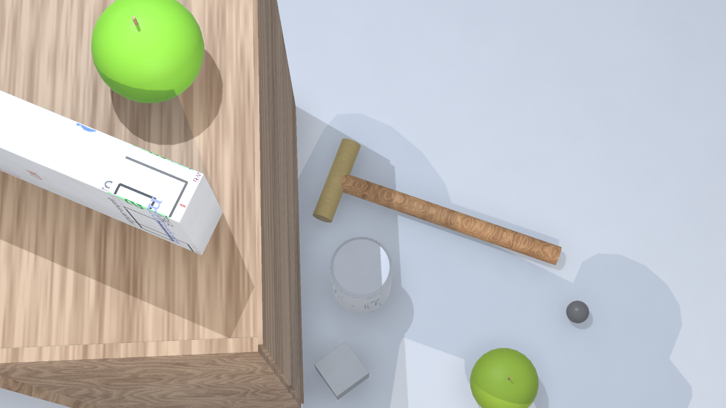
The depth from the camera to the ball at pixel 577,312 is 1199 millimetres.
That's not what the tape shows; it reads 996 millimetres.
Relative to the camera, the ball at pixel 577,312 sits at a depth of 996 millimetres.
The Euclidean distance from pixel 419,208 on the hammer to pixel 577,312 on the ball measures 196 millimetres.
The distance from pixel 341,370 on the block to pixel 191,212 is 455 millimetres.
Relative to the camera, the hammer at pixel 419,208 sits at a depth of 1030 millimetres.
